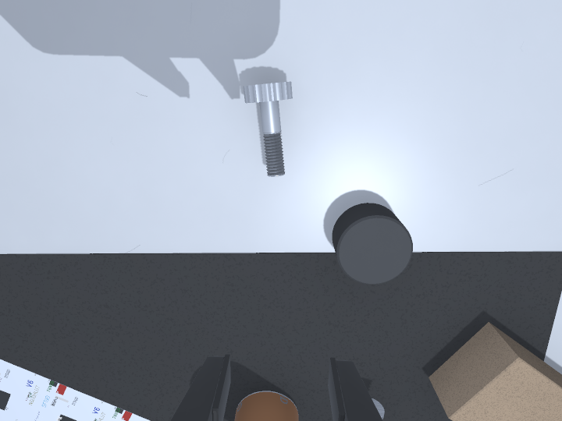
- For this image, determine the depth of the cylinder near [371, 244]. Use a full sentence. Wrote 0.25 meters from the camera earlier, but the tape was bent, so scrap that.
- The cylinder near [371, 244] sits 0.235 meters from the camera.
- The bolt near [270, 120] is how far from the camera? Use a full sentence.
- The camera sees the bolt near [270, 120] at a depth of 0.221 meters.
